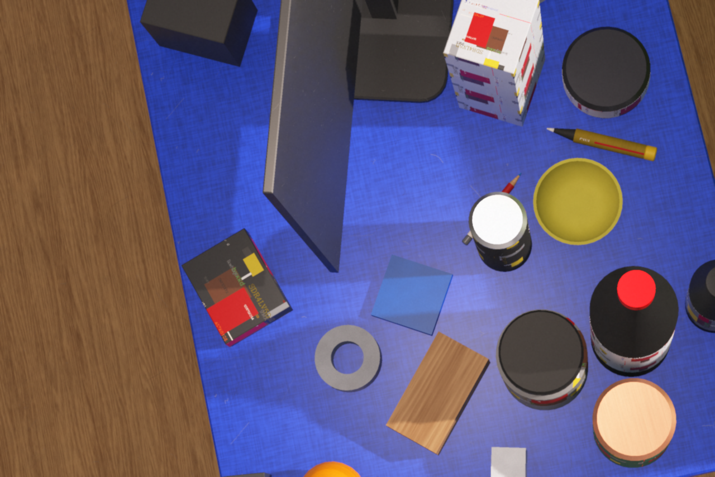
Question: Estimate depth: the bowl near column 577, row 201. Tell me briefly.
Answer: Somewhere near 1.83 m.

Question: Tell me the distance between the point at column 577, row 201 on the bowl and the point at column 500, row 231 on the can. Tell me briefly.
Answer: Straight line: 0.16 m.

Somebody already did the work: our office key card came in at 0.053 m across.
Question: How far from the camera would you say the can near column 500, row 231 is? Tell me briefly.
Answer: Depth: 1.7 m.

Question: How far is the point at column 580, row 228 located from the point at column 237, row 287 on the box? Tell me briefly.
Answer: Just about 0.34 m.

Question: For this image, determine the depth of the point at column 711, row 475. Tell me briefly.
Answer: 2.68 m from the camera.

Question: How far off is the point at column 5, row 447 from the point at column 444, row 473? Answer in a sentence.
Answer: They're about 1.18 m apart.

